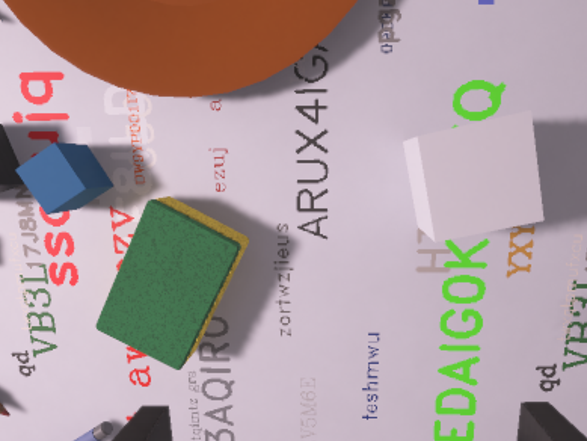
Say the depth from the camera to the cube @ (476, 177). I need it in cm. 19.1 cm
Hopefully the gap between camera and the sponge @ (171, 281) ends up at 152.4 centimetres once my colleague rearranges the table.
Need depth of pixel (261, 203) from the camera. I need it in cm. 25.9 cm
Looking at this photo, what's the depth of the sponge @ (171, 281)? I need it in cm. 24.4 cm
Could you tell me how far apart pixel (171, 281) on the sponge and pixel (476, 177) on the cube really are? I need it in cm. 17.4 cm
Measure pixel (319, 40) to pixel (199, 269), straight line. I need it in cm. 14.1 cm
